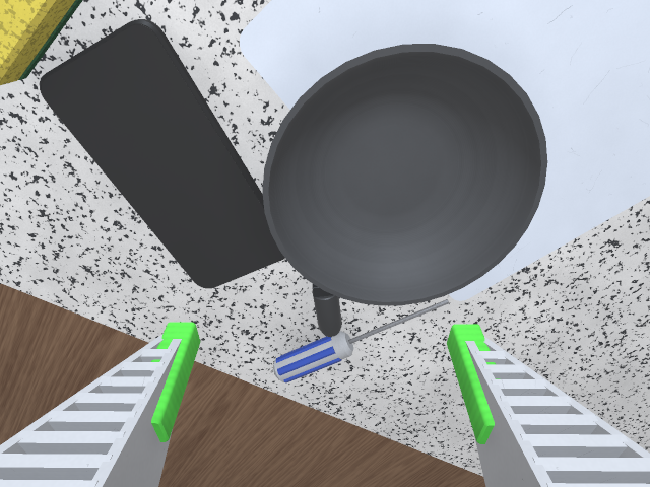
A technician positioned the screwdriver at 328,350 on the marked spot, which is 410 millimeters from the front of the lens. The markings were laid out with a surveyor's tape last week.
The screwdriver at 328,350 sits 410 millimeters from the camera.
